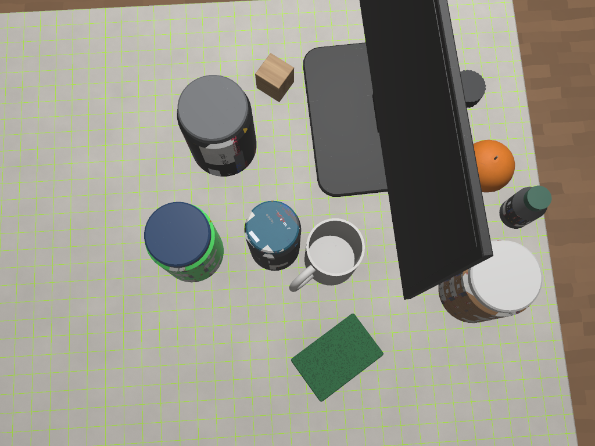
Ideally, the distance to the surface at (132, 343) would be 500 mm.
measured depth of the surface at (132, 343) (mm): 834
